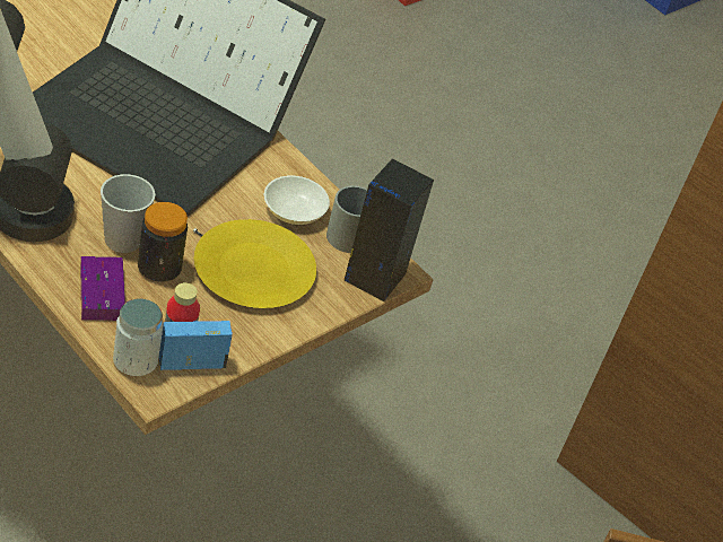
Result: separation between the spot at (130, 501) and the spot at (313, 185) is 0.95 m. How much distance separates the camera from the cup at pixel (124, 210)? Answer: 2.67 m
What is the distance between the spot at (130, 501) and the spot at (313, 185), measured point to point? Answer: 0.95 m
